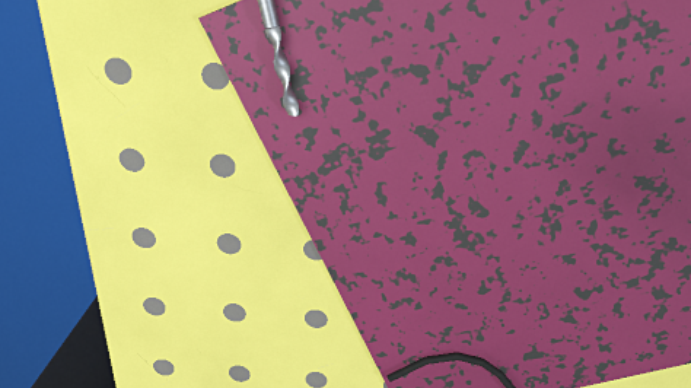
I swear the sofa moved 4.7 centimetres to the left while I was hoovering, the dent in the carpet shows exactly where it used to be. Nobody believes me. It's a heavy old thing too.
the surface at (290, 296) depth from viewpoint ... 30.6 centimetres
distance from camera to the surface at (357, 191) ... 27.2 centimetres
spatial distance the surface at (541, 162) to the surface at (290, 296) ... 13.2 centimetres
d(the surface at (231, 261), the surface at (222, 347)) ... 5.4 centimetres
